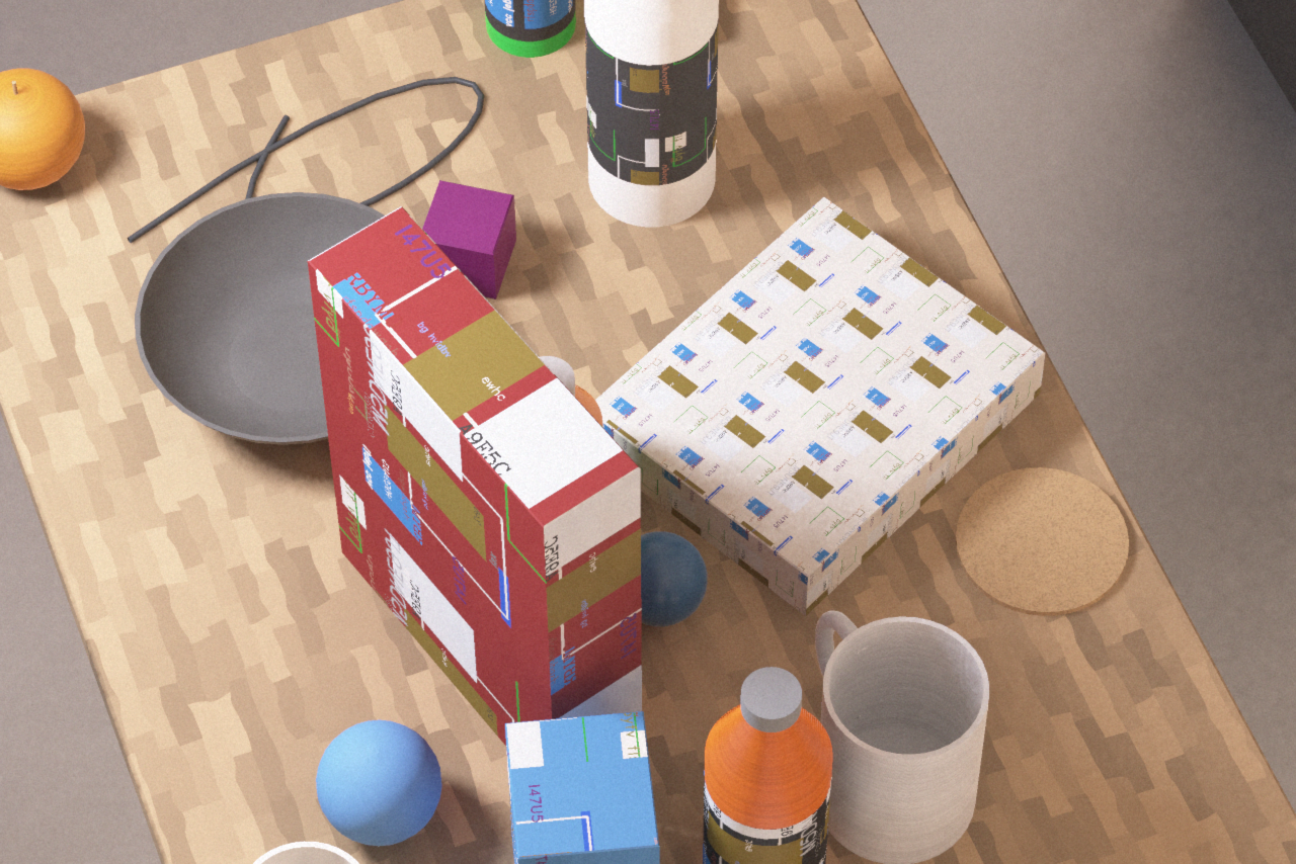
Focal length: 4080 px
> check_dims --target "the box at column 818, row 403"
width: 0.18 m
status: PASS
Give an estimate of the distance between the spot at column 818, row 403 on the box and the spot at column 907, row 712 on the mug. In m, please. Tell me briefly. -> 0.17 m
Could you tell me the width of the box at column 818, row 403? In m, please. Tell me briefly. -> 0.18 m
